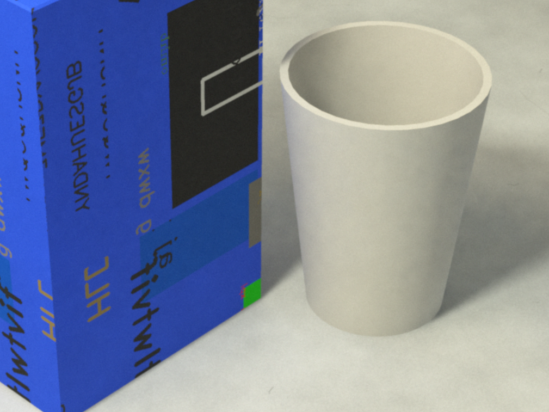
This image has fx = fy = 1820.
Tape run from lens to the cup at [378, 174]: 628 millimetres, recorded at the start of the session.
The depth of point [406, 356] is 671 millimetres.
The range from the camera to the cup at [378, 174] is 628 millimetres.
